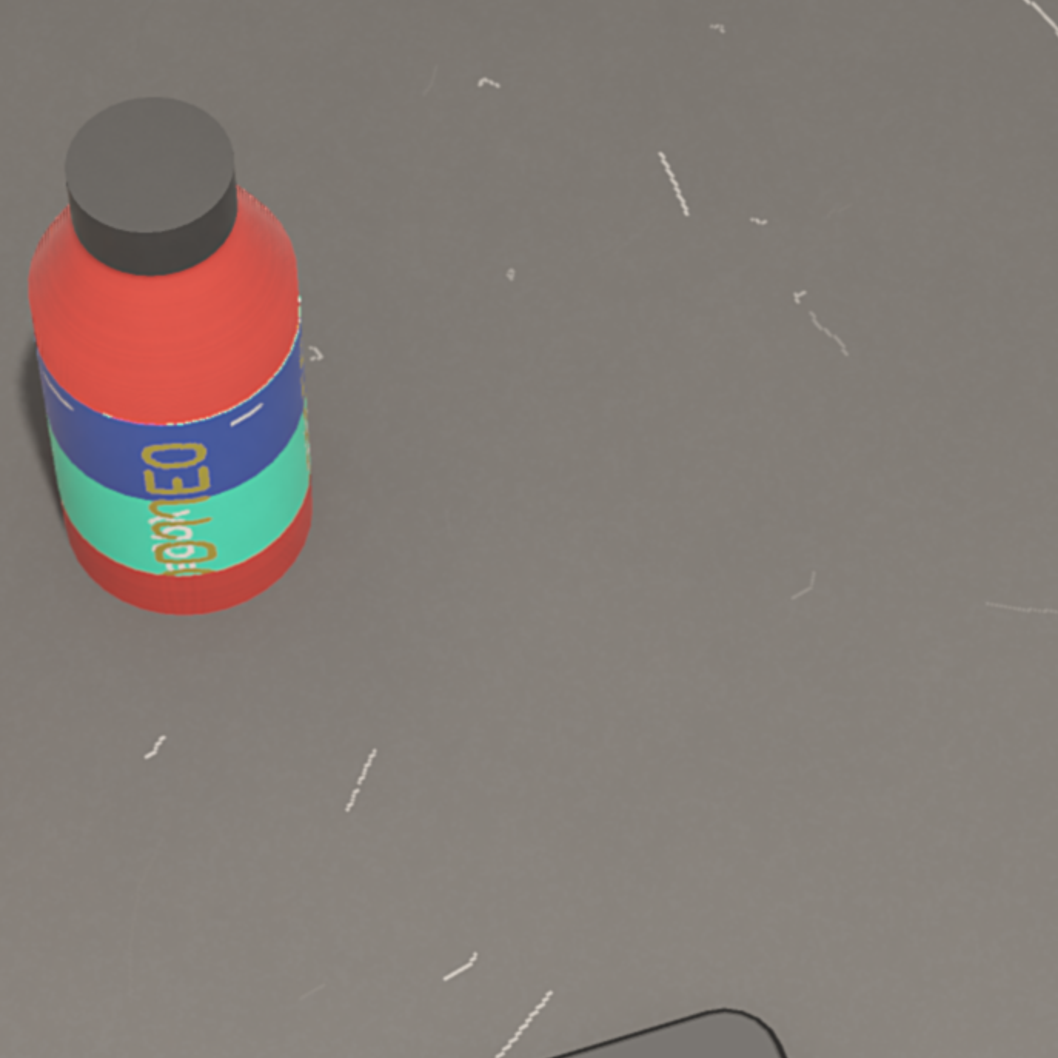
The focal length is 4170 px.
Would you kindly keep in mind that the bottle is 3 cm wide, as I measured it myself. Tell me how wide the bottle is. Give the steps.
Real size ≈ 3.0 cm (from the question)
Answer: 3.0 cm
